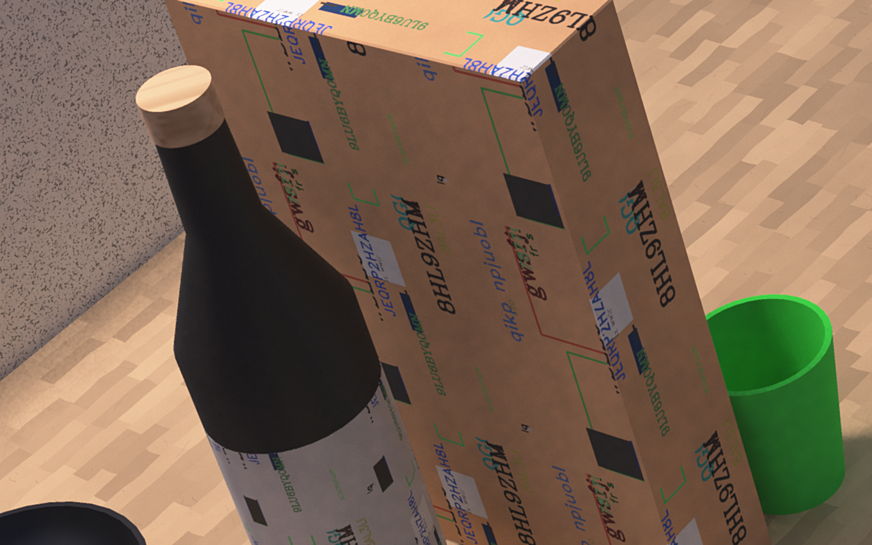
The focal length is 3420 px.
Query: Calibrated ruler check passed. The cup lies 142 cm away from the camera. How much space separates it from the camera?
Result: It's 142 cm away.
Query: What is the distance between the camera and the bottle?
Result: 133 cm from the camera.
